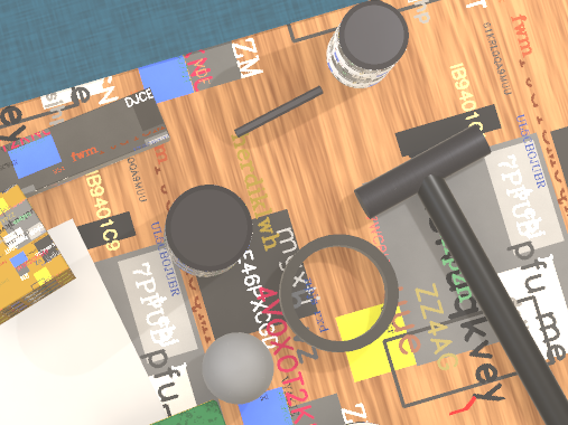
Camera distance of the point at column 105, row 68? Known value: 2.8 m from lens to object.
2.8 m

